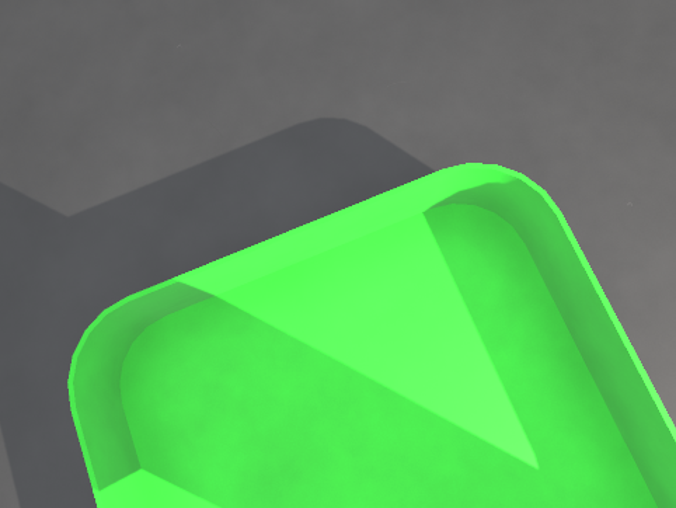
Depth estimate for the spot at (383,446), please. 36.1 centimeters
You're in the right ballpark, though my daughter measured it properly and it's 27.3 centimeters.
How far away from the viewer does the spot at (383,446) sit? 27.3 centimeters
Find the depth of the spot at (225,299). 29.1 centimeters
